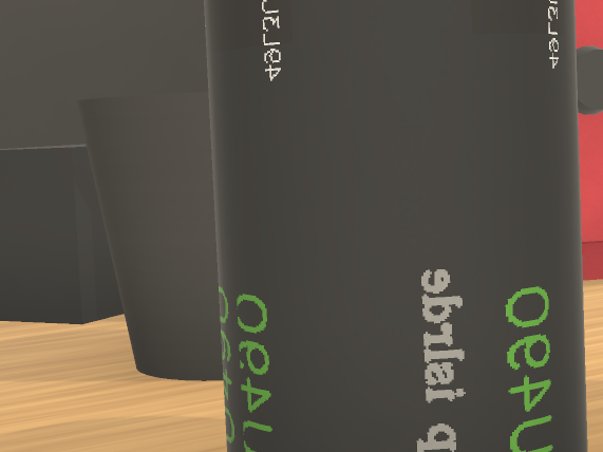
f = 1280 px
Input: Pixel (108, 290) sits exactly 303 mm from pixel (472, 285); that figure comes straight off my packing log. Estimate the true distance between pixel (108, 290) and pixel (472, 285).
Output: 303 mm
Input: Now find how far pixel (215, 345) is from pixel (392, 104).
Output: 164 mm
